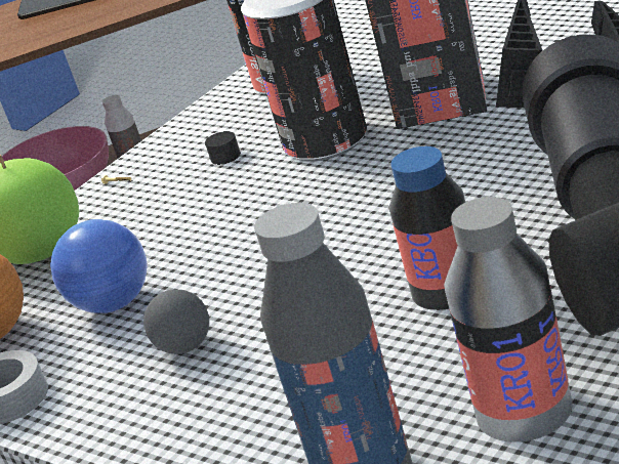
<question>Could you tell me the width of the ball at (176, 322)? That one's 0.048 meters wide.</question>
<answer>0.048 meters</answer>
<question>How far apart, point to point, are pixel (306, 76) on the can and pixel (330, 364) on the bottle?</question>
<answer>0.482 meters</answer>
